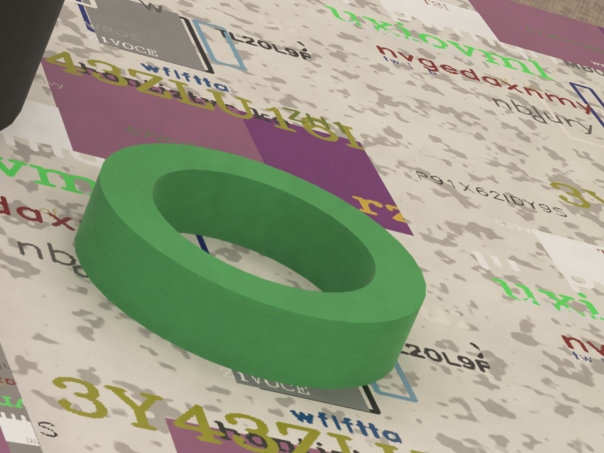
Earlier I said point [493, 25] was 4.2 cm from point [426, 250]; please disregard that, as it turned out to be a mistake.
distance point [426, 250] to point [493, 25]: 31.2 cm
